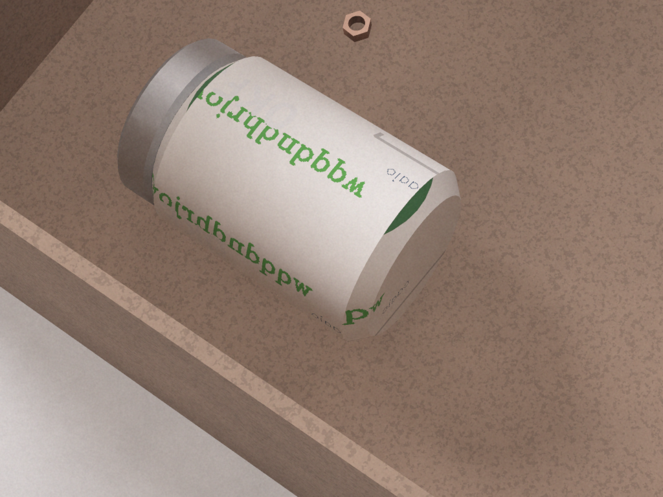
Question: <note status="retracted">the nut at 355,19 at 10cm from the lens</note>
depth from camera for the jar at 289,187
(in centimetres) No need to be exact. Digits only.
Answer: 43

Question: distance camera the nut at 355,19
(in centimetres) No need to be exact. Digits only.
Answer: 52

